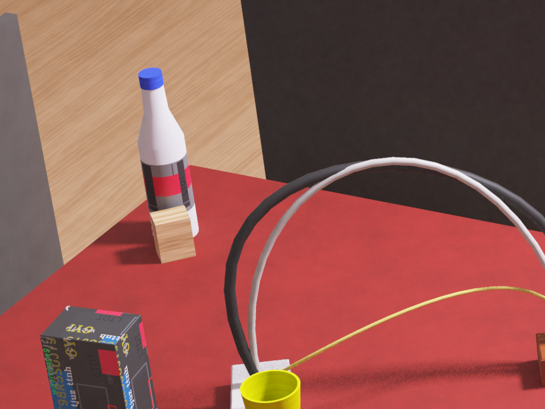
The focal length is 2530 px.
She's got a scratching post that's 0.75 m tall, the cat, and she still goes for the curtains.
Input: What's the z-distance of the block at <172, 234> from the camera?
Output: Around 3.21 m.
